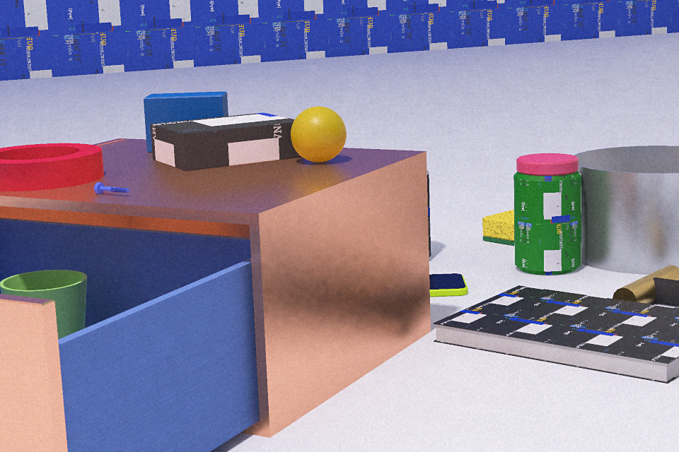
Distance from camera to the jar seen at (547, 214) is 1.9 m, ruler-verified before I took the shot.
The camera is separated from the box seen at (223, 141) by 1.56 m.
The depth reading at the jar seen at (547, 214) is 1.9 m.
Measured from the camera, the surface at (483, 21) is 6.06 m away.
